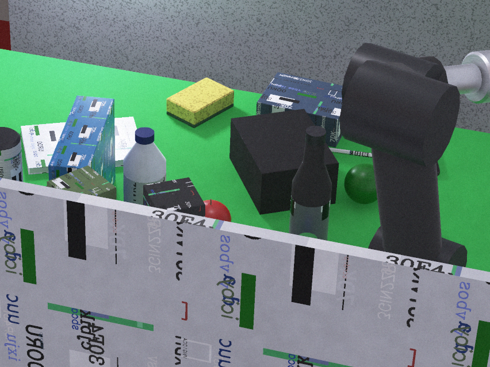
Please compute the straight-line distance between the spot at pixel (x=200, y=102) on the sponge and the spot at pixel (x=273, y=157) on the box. 0.27 metres
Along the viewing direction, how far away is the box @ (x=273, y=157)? 2.44 metres
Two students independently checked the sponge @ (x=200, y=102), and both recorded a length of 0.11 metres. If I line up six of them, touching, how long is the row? 0.66 metres
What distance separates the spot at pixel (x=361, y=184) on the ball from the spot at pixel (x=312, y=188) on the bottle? 0.2 metres
